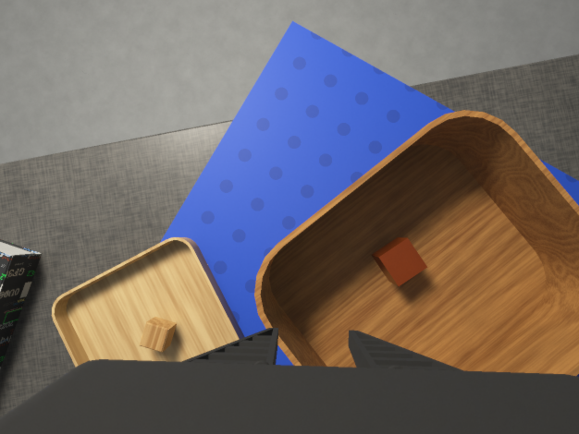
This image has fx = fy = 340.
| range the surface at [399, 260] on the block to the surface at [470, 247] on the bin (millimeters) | 80 |
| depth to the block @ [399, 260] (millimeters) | 288 |
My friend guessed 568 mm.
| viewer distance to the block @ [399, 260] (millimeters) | 288 |
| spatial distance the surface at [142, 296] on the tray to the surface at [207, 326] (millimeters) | 66 |
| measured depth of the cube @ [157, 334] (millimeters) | 297 |
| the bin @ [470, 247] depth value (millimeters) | 316 |
